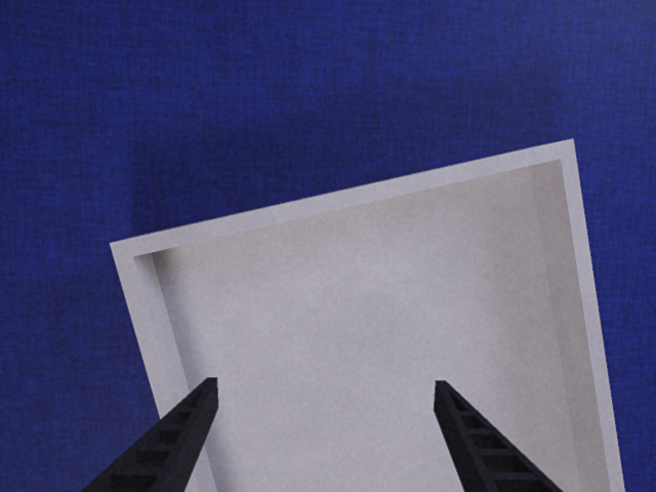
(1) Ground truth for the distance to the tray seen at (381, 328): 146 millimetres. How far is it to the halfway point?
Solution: 73 millimetres
